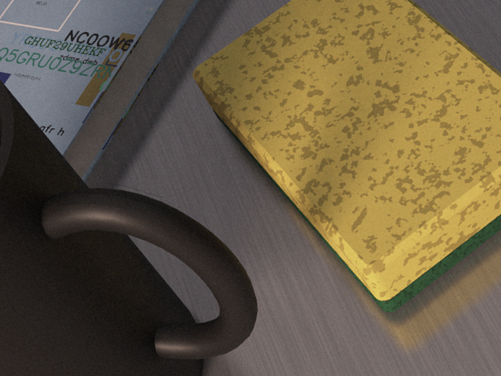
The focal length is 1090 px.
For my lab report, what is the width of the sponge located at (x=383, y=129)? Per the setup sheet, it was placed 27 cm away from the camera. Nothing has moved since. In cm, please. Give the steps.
Distance = 27.0 cm (from the question)
Endpoints: (290, 201), (469, 47)
Apparent size = √((469 − 290)² + (201 − 47)²) = 236 px
Real size = distance × apparent size / focal length = 27.0 × 236 / 1090 = 5.8 cm
